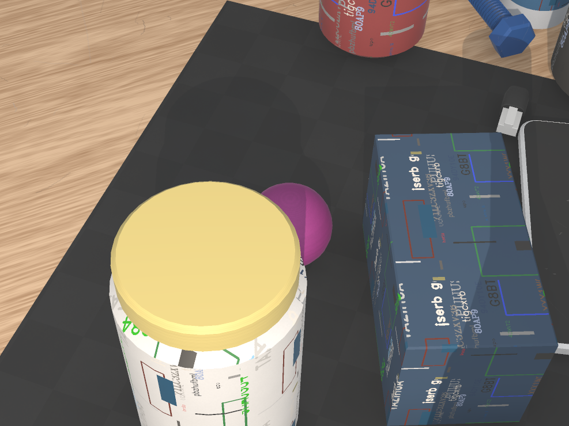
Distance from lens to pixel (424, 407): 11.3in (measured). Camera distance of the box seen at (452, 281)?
10.7in.
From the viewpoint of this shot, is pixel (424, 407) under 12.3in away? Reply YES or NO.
YES.
